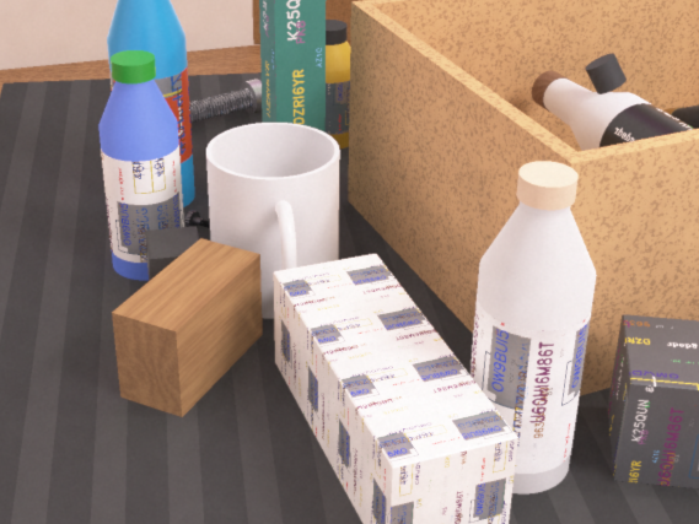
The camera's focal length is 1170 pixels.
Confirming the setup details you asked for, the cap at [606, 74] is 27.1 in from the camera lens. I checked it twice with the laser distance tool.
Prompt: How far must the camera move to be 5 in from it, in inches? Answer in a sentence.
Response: Going by the figure you gave, it's 22.1 in.

